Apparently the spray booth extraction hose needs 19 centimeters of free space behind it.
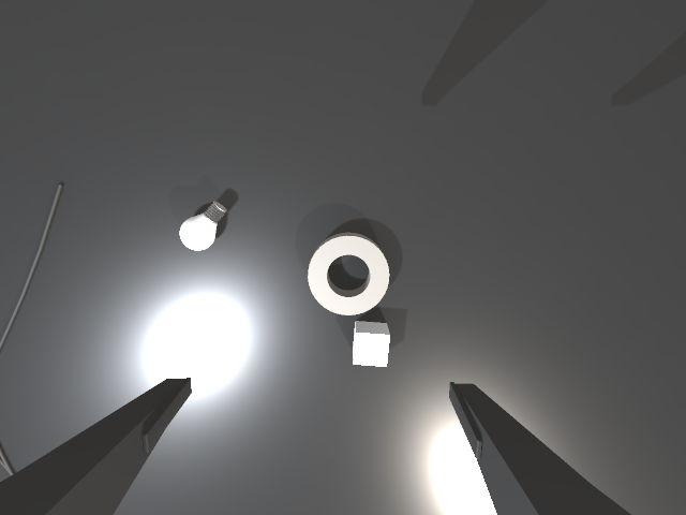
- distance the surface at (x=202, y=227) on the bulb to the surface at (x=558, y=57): 28.1 centimeters
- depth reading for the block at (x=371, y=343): 30.8 centimeters
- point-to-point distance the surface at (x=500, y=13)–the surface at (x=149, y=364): 37.5 centimeters
